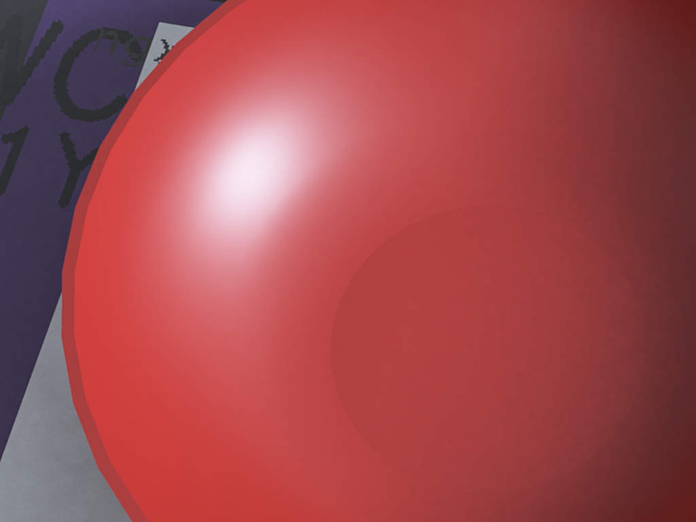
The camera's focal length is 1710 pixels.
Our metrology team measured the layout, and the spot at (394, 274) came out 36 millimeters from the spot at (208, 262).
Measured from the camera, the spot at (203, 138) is 325 millimeters away.
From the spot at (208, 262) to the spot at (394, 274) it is 36 millimeters.
